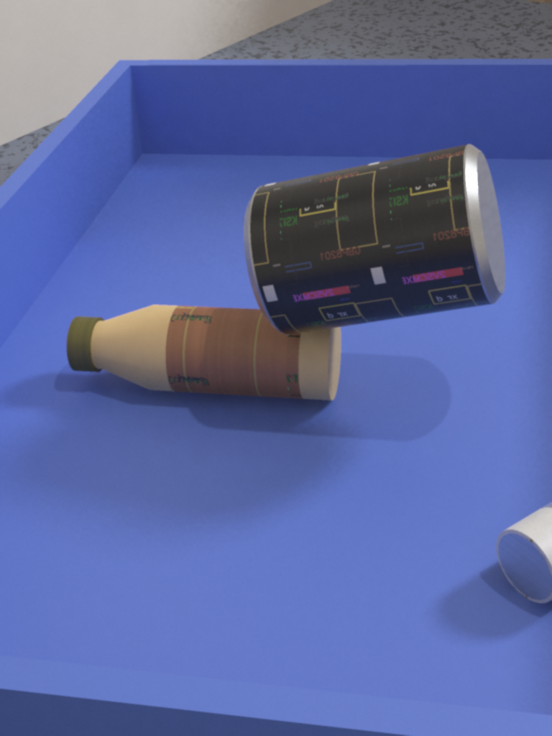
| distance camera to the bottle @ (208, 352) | 56.6 centimetres |
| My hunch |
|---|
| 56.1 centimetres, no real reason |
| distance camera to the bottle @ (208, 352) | 56.6 centimetres |
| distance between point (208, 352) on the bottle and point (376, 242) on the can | 11.9 centimetres |
